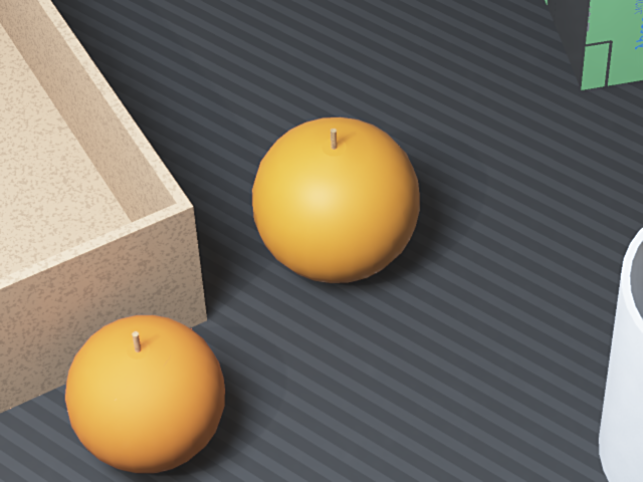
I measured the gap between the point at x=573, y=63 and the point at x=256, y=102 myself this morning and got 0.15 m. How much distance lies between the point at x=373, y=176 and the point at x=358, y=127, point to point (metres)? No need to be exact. Approx. 0.03 m
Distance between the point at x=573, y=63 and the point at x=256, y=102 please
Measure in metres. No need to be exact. 0.15 m
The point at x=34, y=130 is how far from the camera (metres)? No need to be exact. Approx. 0.9 m
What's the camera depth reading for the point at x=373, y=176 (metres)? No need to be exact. Approx. 0.8 m
